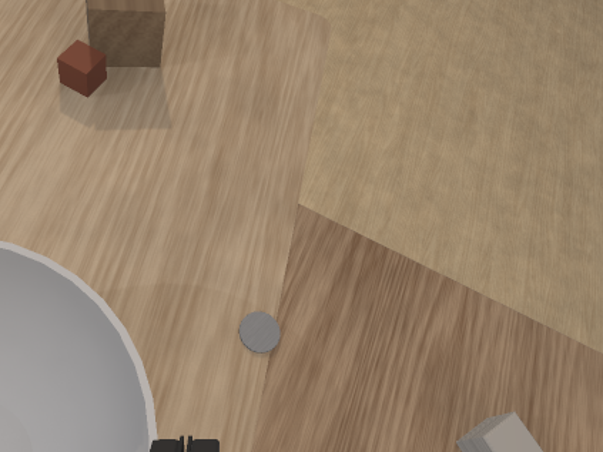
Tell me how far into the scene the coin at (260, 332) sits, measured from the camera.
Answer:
The camera is 282 mm from the coin at (260, 332).
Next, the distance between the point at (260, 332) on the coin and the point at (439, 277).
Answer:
Roughly 130 mm.
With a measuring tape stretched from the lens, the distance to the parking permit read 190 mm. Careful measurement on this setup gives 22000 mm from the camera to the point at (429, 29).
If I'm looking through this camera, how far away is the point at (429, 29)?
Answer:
22000 mm can't be right. It looks like about 1535 mm.
